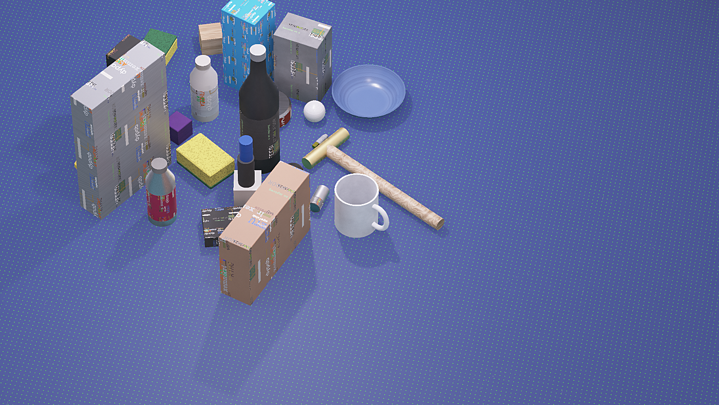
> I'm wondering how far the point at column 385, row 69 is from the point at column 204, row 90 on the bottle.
0.38 m
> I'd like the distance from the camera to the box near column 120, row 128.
5.32 m
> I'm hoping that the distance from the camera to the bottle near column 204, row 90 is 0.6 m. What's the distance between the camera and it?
5.55 m
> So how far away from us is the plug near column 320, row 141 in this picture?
5.57 m
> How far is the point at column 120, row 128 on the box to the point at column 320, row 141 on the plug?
0.44 m
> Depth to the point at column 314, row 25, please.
5.56 m
